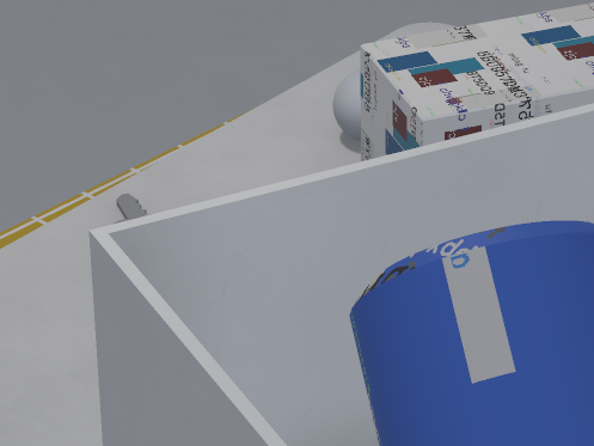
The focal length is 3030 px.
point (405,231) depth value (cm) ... 94
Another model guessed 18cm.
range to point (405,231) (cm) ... 94
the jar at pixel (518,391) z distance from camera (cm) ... 82
